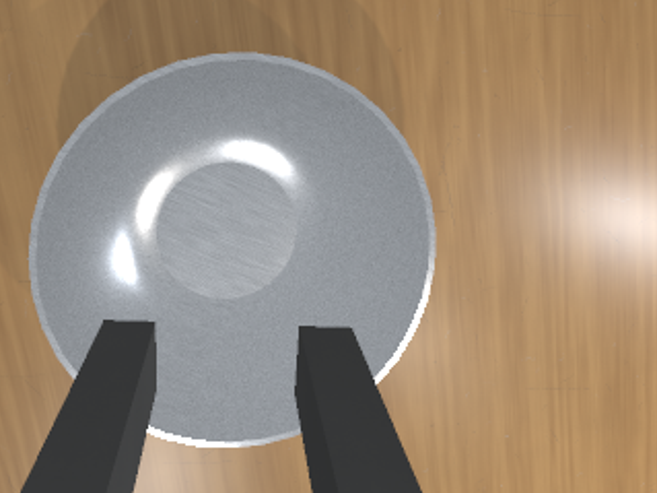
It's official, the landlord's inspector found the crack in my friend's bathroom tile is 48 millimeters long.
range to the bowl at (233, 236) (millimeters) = 264
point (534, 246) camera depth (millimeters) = 328
